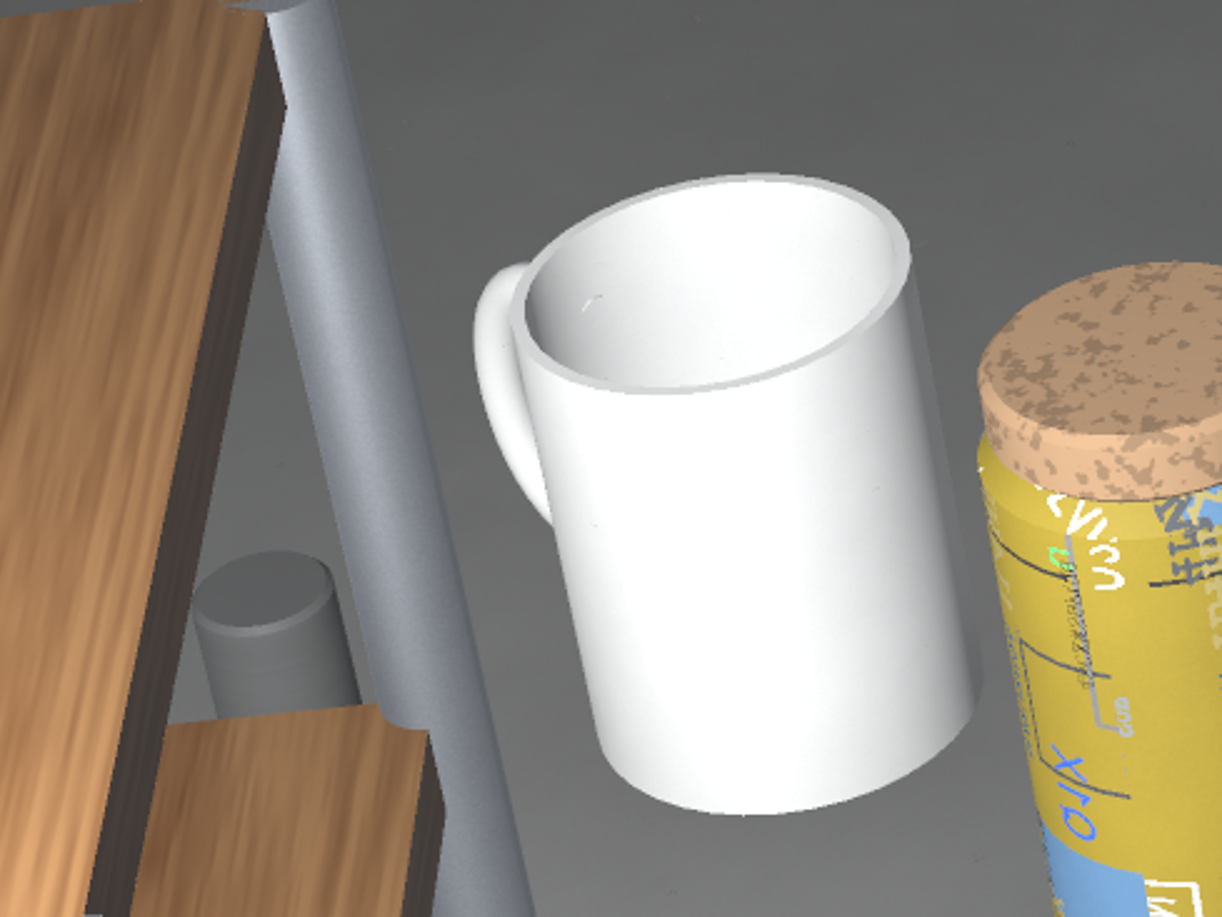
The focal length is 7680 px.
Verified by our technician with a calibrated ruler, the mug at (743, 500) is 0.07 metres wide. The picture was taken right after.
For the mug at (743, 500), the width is 0.07 metres.
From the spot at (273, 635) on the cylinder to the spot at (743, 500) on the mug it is 0.1 metres.
